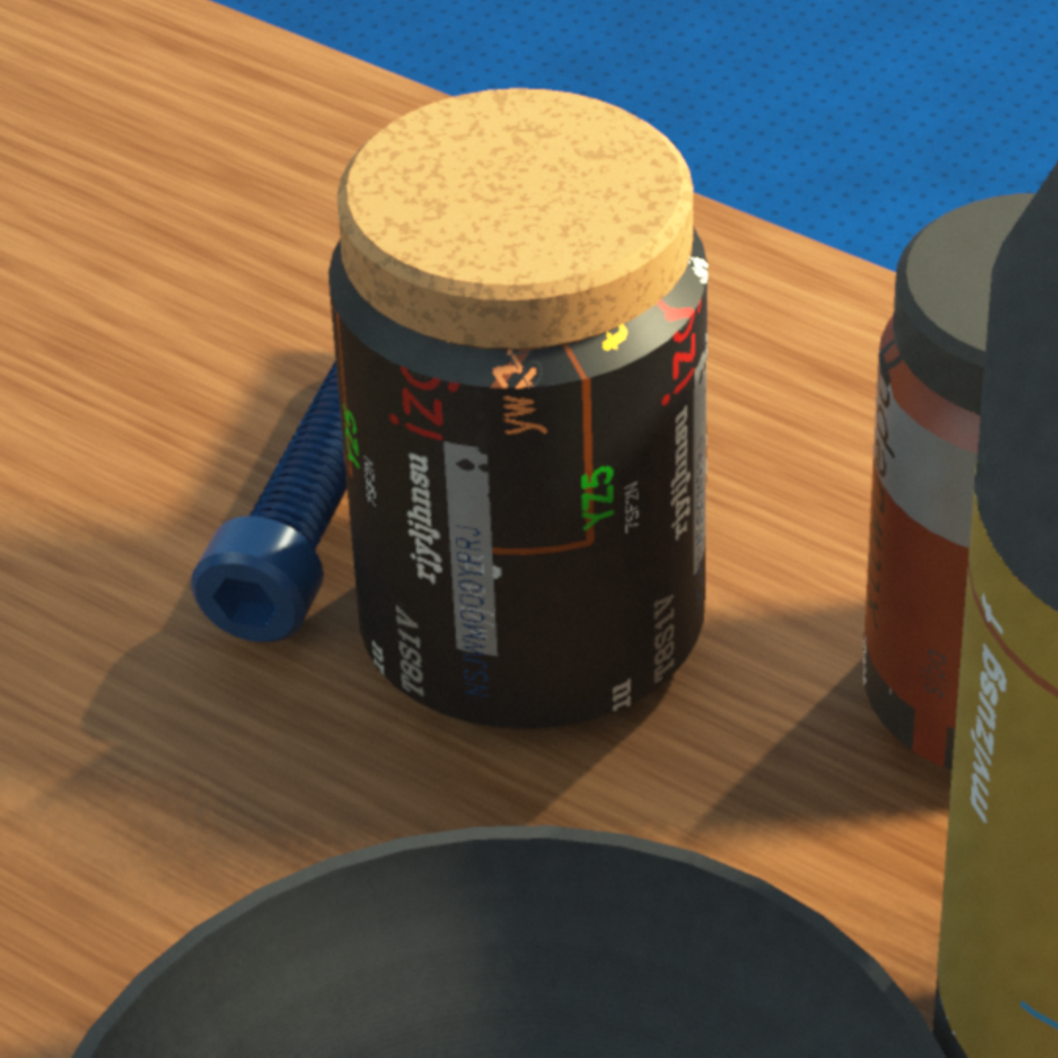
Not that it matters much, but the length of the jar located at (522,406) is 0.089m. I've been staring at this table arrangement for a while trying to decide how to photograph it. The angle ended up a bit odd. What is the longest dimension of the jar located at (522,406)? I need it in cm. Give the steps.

Actual size = 8.9 cm (your figure)
Answer: 8.9 cm
